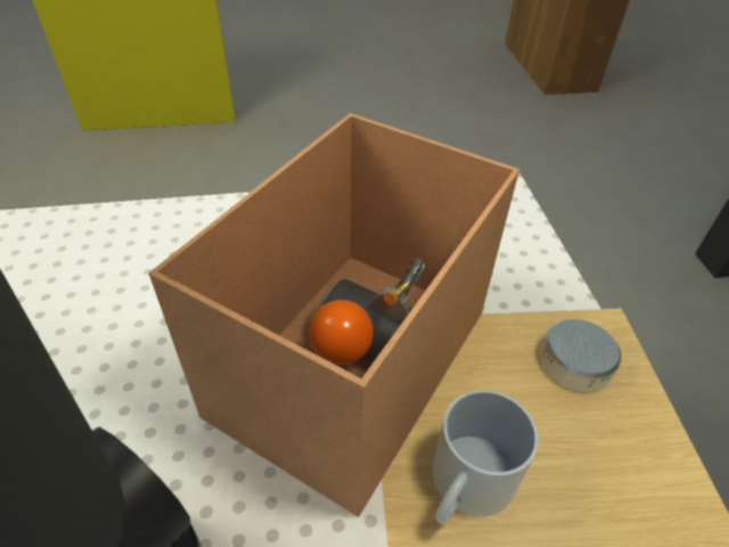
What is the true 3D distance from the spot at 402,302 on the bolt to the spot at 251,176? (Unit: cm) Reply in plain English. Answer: Straight-line distance, the spot at 402,302 on the bolt to the spot at 251,176: 158.7 cm.
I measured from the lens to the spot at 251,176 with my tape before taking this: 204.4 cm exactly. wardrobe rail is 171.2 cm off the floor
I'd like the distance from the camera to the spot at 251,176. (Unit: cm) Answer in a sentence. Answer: Relative to the camera, the spot at 251,176 sits at a depth of 204.4 cm.
